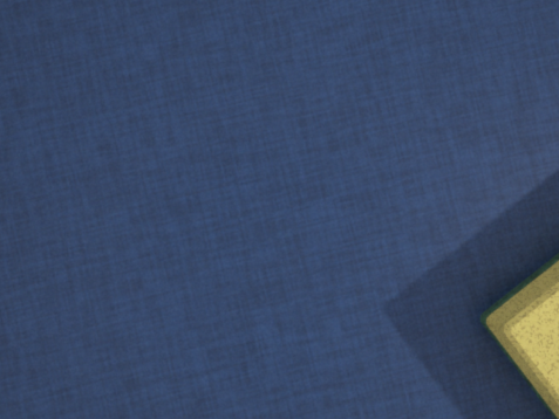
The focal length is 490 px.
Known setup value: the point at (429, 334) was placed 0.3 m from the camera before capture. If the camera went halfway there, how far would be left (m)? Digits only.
0.15

